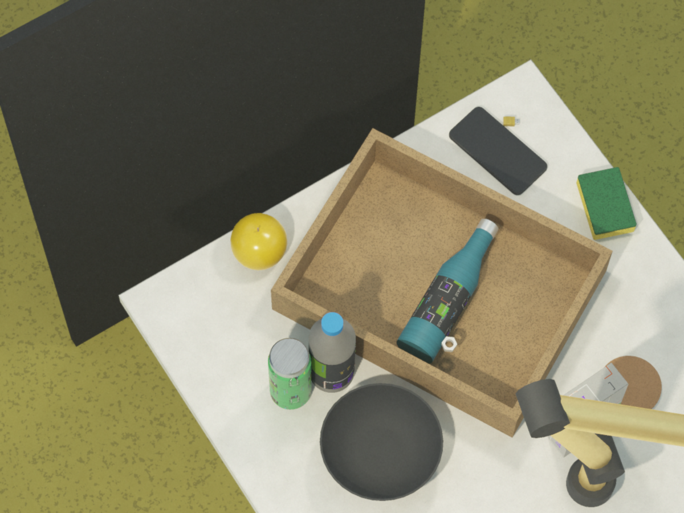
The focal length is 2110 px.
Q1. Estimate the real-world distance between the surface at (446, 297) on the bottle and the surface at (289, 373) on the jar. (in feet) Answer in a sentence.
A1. The segment joining the surface at (446, 297) on the bottle and the surface at (289, 373) on the jar has a length of 0.9 feet.

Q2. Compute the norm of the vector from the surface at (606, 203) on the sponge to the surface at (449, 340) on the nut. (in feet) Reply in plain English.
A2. Straight-line distance, the surface at (606, 203) on the sponge to the surface at (449, 340) on the nut: 1.1 feet.

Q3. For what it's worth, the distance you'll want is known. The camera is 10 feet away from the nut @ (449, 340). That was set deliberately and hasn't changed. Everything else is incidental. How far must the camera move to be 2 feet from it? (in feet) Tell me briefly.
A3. That comes to 8 feet.

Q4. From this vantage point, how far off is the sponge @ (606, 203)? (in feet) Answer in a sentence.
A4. The camera sees the sponge @ (606, 203) at a depth of 10.4 feet.

